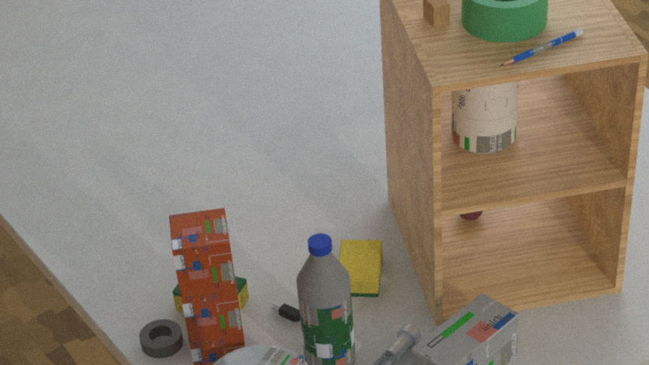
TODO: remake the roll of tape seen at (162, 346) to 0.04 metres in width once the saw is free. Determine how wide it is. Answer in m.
0.06
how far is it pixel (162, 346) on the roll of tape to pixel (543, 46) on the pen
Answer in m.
0.64
